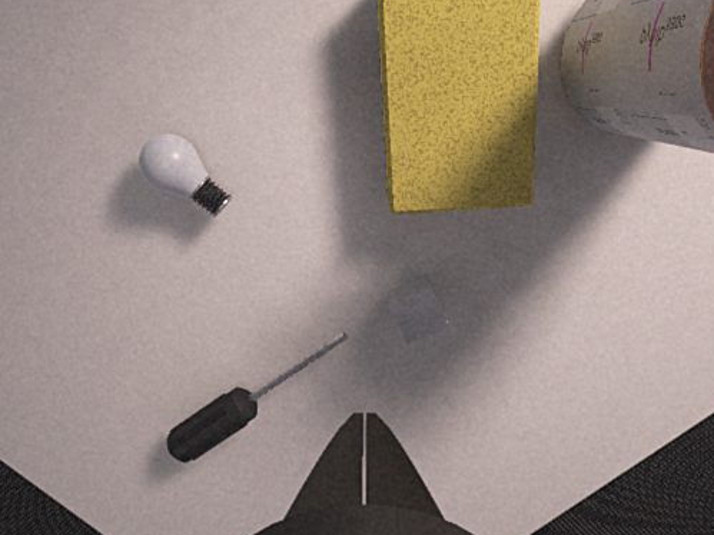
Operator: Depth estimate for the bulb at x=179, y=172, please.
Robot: Its depth is about 9.9 in.
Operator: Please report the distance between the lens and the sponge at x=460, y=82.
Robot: 9.2 in.
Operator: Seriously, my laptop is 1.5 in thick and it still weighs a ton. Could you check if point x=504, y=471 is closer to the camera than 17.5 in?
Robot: Yes.
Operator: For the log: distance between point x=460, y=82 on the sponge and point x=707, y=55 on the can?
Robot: ~4.1 in
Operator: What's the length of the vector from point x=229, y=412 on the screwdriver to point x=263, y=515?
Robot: ~3.4 in
